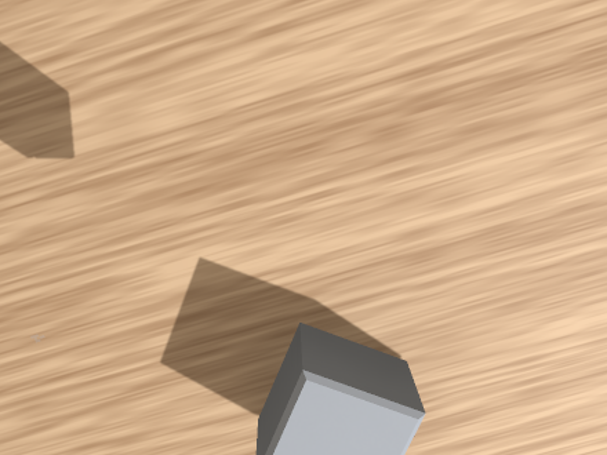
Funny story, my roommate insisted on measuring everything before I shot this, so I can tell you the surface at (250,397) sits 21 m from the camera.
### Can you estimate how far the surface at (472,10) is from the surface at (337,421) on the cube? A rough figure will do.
10 cm

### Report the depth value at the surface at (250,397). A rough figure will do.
About 21 cm, going by the photo. Is 21 m a typo?

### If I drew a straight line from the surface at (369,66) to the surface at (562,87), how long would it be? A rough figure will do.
5 cm

